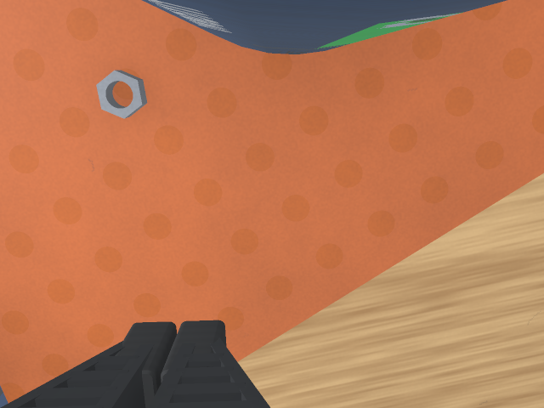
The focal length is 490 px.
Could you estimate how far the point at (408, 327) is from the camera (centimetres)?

13.9 centimeters.

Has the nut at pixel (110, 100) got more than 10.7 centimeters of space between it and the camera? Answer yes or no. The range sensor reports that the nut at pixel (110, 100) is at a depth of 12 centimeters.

Yes.

